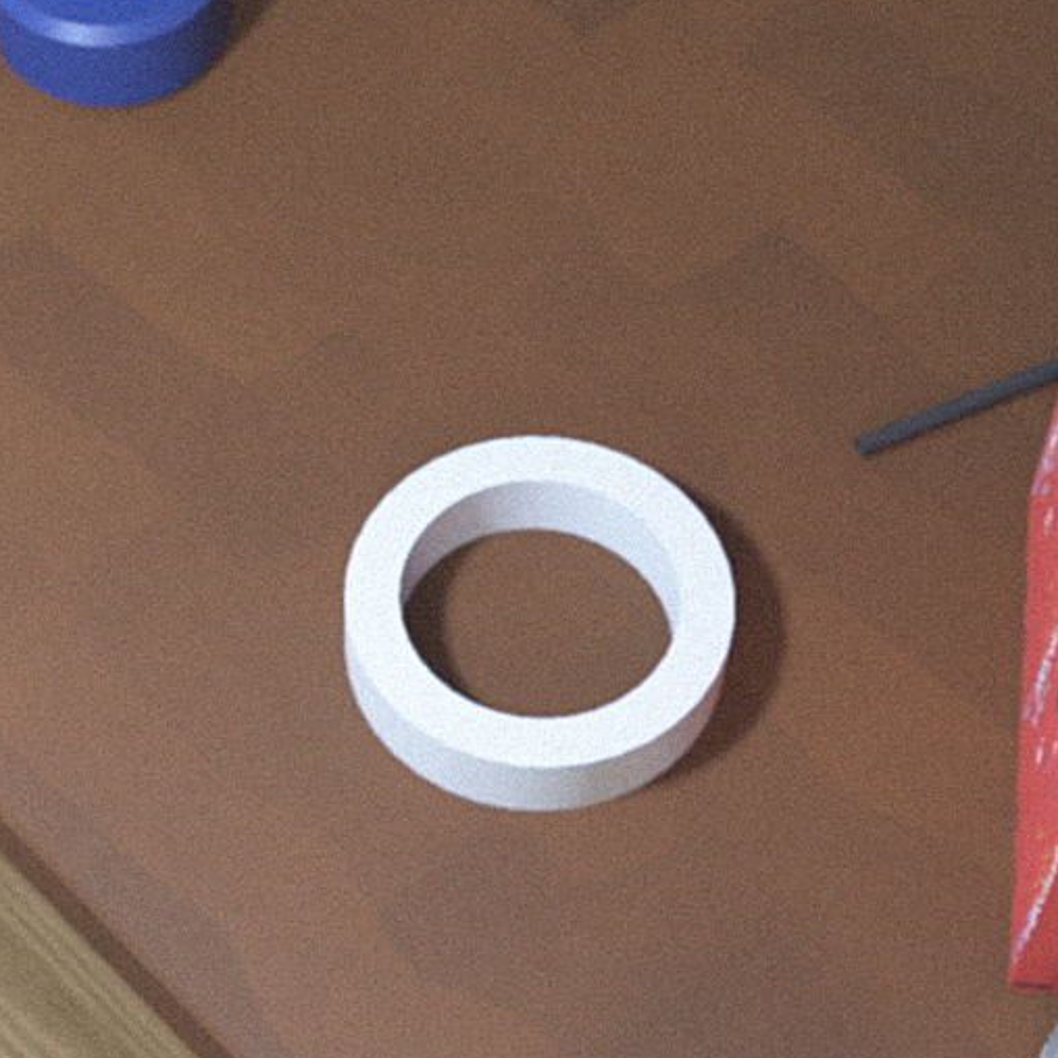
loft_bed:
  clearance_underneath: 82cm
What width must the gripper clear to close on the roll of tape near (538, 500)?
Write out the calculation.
Distance from the camera ~ 89.6 cm
Edge pixels: (346, 623), (732, 623)
Span in the image = 732 - 346 = 386 px
Focal length ~ 3360 px
True span = distance from the camera * span in the image / focal length = 89.6 * 386 / 3360 = 10.3 cm
